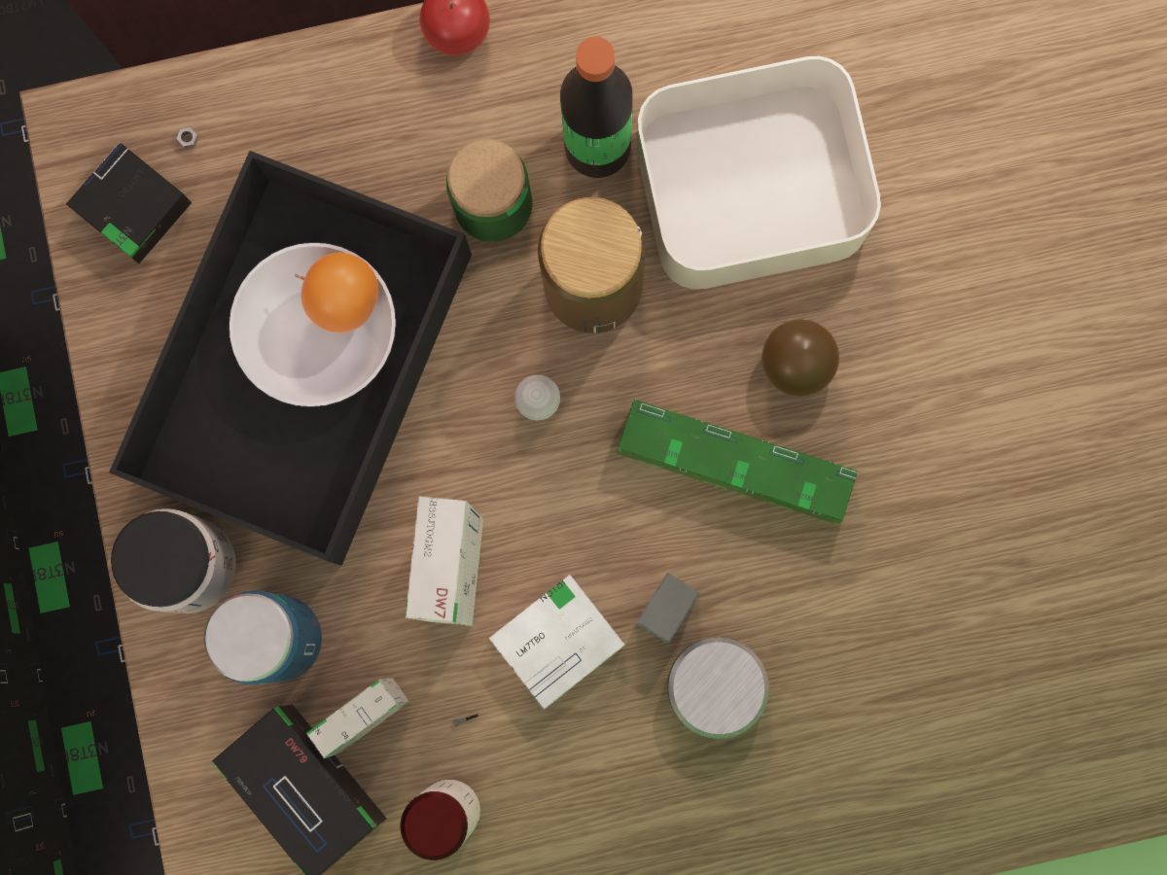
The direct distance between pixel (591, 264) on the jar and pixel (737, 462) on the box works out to 22 centimetres.
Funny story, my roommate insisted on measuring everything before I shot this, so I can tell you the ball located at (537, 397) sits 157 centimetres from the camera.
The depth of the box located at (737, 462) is 156 centimetres.
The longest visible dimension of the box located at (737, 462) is 22 centimetres.
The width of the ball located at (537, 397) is 4 centimetres.
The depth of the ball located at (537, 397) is 157 centimetres.
